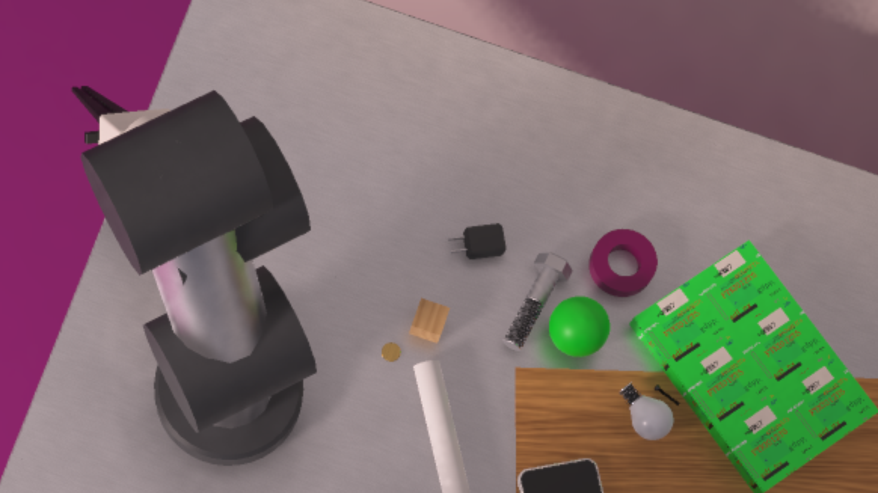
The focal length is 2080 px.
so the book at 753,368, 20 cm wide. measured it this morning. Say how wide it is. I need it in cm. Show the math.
Physical span = 20.0 cm (your figure)
So the width is 20.0 cm.
